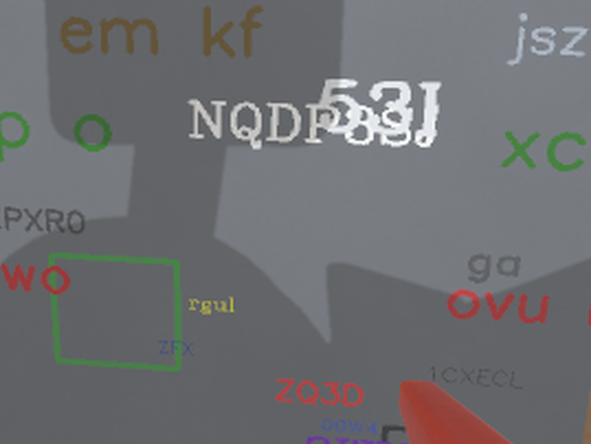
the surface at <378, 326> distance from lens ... 22 cm
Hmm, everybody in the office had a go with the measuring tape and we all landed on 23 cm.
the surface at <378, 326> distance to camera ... 23 cm
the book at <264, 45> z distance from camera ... 20 cm
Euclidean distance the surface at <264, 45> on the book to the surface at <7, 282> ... 7 cm
